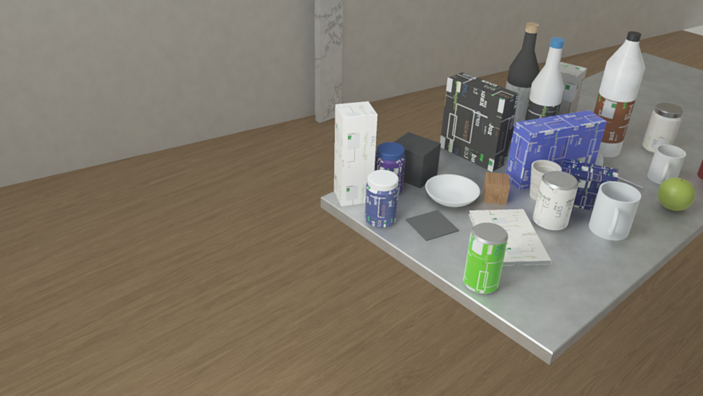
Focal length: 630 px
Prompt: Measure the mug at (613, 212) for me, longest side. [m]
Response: 0.13 meters

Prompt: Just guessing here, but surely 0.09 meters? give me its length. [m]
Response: 0.13 meters

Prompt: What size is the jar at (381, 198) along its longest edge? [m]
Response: 0.12 meters

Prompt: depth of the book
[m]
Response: 1.32 meters

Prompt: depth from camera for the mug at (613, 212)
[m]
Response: 1.3 meters

